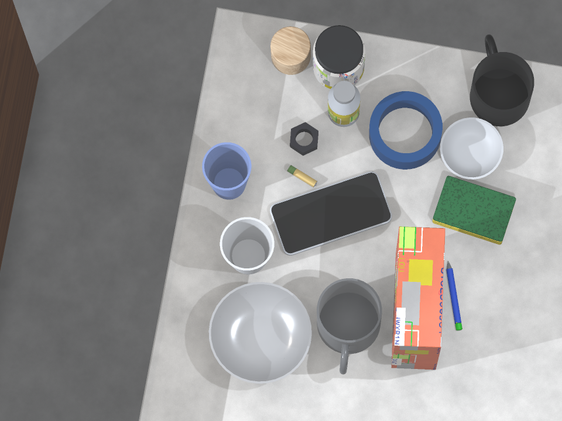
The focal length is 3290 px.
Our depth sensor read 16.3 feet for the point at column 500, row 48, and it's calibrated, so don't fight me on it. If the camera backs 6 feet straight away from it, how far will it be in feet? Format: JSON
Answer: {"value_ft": 22.3}
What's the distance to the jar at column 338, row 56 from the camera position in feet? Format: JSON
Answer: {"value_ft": 13.8}
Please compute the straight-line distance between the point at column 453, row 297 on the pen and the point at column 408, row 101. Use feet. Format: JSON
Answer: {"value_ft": 0.9}
